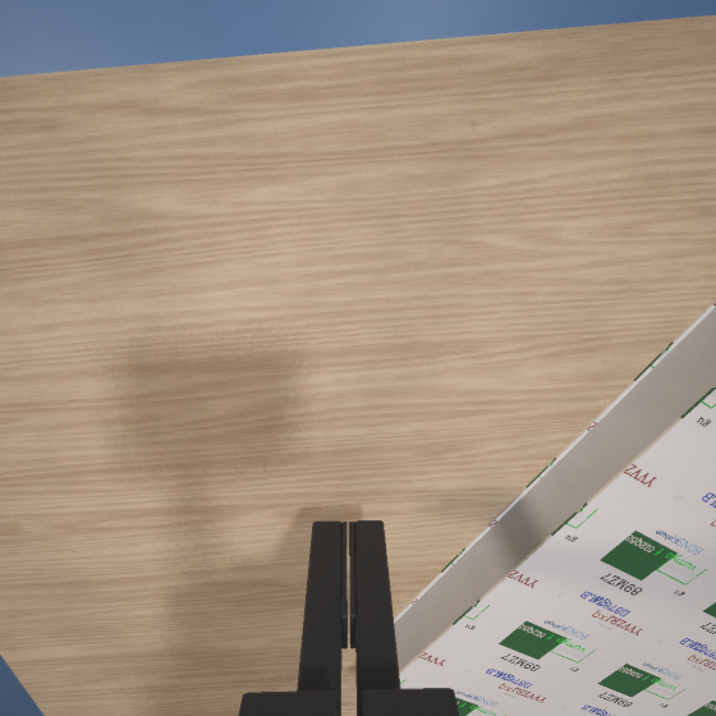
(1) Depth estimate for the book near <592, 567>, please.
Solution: Roughly 15.5cm from the viewpoint.
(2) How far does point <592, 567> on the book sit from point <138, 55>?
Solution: Straight line: 107.7cm.
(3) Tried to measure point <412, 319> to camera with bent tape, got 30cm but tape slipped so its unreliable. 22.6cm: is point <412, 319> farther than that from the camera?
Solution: No
